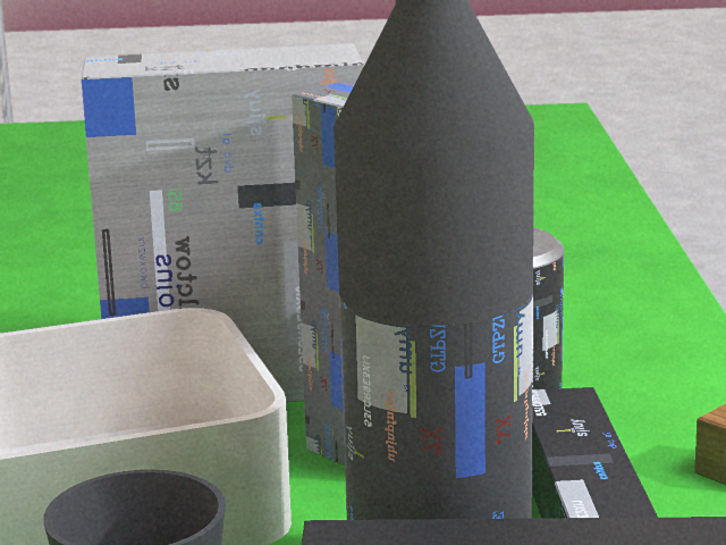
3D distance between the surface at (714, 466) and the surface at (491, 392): 22.4cm
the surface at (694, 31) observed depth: 492.5cm
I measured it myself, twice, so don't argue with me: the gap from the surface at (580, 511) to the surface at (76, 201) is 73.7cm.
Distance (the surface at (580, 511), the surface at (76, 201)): 73.7cm
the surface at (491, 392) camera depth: 75.2cm
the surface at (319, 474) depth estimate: 94.9cm
